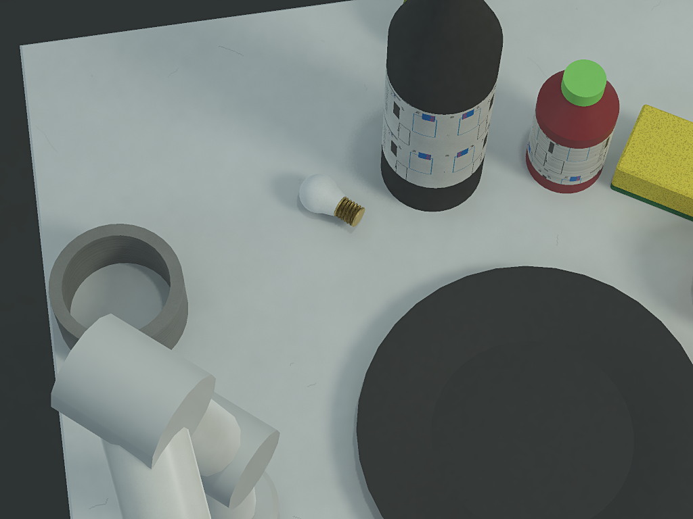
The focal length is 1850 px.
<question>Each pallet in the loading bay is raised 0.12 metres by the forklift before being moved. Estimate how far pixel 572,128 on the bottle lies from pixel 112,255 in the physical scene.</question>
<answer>0.34 metres</answer>
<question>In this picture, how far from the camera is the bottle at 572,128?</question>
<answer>1.3 metres</answer>
